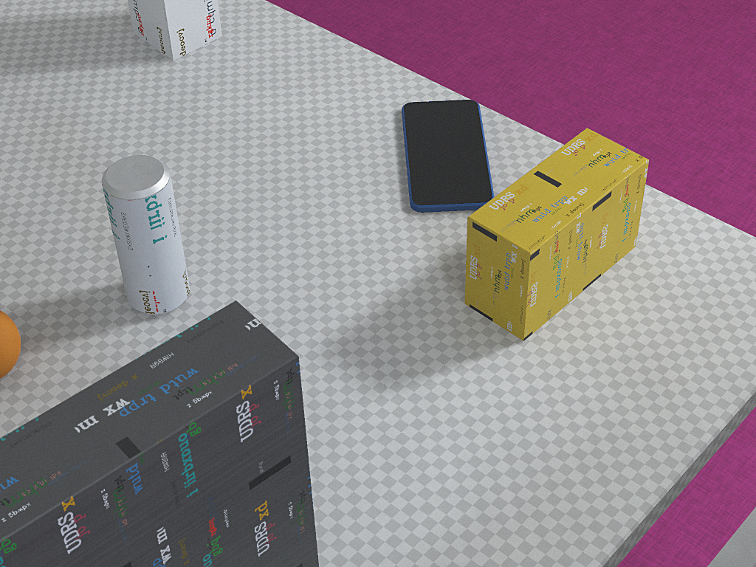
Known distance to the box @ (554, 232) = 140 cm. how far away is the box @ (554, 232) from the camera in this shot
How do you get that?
Distance = 140.0 cm (as stated)
There's nothing to calculate: the depth is 140.0 cm.
